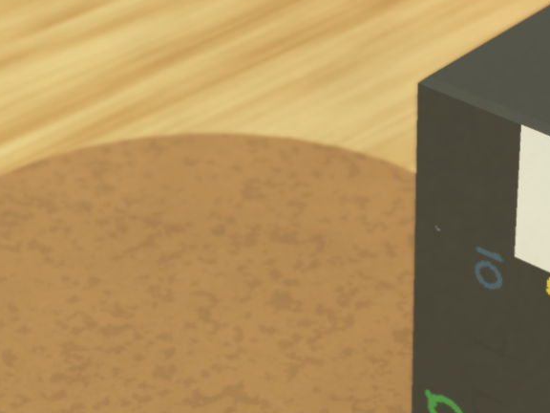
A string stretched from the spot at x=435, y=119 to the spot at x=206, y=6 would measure 160 mm.
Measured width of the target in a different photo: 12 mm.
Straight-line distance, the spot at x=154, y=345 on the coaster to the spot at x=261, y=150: 53 mm.
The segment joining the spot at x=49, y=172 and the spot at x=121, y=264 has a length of 29 mm.
